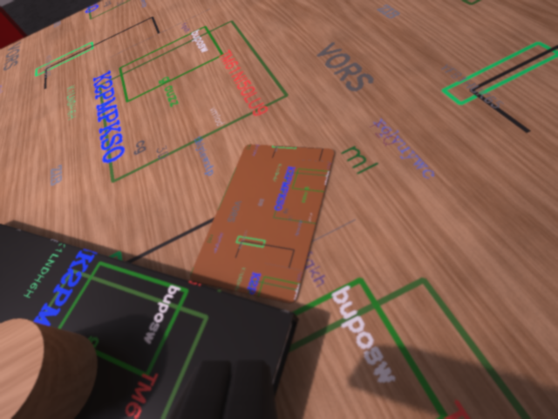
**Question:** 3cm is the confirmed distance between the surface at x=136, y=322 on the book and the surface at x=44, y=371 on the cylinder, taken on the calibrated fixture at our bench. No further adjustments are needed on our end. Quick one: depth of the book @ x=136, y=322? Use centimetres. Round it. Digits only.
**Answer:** 12

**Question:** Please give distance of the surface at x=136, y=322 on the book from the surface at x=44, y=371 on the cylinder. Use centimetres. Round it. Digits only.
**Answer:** 3

